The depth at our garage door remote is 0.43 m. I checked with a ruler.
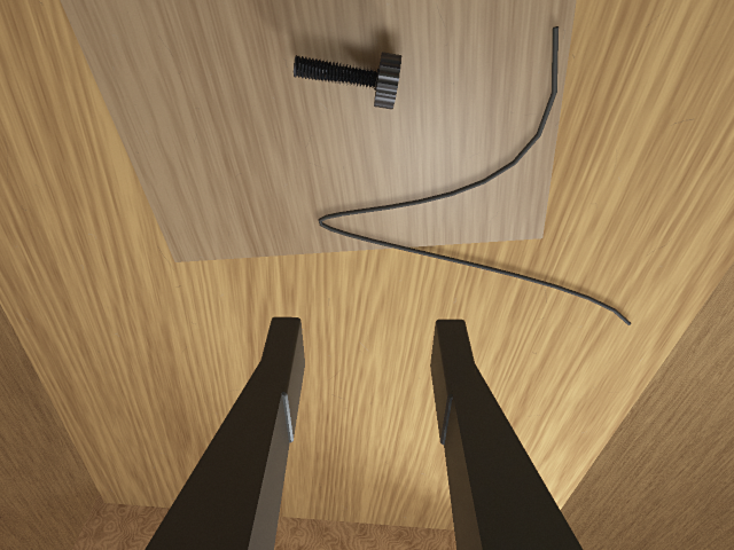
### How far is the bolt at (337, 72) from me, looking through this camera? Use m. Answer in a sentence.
The depth is 0.264 m.

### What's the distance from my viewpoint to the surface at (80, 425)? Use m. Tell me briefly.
Looks like 0.519 m.

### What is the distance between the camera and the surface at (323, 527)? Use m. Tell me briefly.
0.625 m or so.

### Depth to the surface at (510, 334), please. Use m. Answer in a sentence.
That's 0.409 m.

